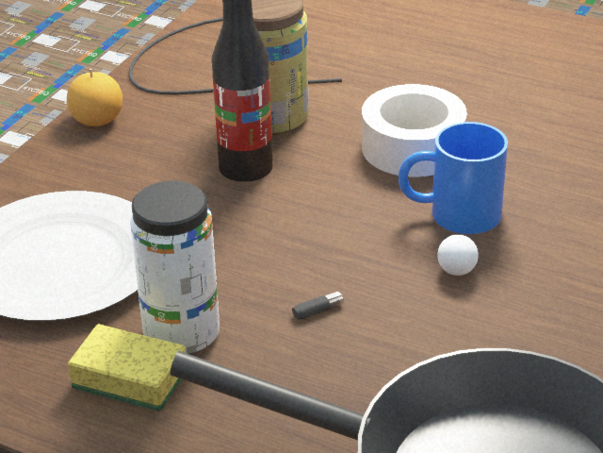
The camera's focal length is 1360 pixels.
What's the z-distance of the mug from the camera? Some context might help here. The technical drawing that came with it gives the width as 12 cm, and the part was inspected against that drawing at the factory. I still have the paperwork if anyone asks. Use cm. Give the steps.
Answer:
True size = 12.0 cm (your figure)
Opposite edges: (400, 172), (504, 180)
Size in pixels = √((504 − 400)² + (180 − 172)²) = 104 px
Depth = focal length × true size ÷ size in pixels = 1360 × 12.0 ÷ 104 = 156.9 cm
